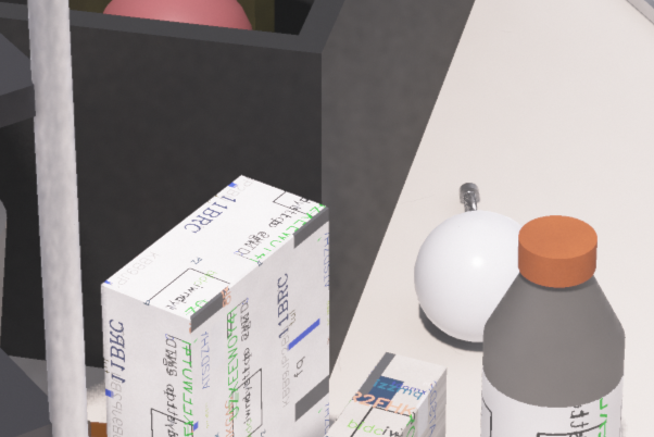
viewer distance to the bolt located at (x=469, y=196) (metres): 1.7
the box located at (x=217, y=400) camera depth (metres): 1.3
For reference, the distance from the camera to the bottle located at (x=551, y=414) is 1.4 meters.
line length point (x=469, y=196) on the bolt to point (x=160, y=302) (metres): 0.4
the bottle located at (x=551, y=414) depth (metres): 1.4
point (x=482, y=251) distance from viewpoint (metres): 1.6
